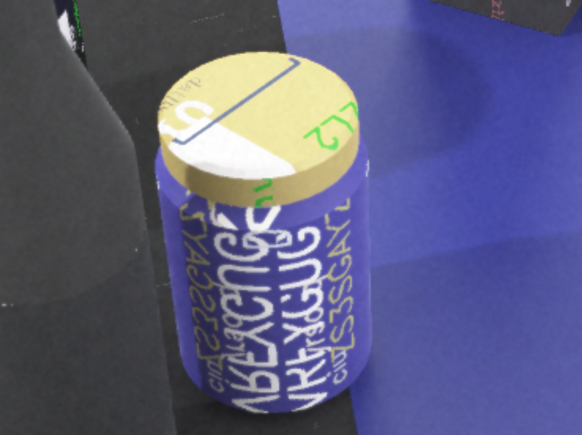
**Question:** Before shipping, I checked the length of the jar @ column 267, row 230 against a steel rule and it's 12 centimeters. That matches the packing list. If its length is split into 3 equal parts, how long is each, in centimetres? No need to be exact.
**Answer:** 4 centimeters

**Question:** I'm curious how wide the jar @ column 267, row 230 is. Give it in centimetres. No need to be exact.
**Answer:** approx. 6 centimeters

